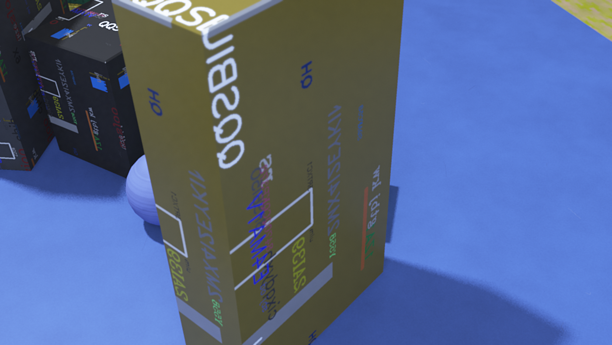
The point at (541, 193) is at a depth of 36.8 cm.
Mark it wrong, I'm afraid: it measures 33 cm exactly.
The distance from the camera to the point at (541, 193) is 33 cm.
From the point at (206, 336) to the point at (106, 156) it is 14.3 cm.
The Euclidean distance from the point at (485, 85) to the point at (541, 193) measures 10.1 cm.
